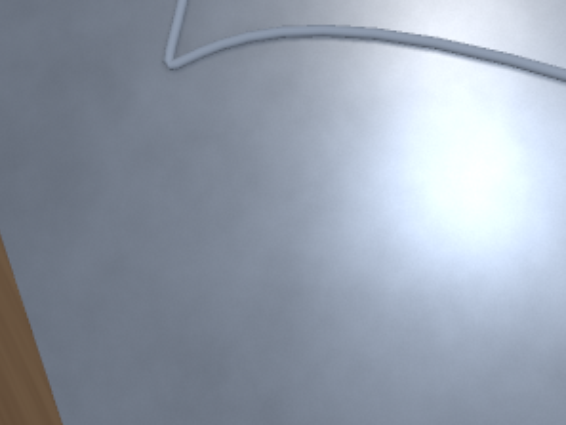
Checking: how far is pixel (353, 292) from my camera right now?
354 mm

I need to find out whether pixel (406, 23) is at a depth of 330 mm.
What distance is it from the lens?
354 mm

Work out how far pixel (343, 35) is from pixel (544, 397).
179 mm

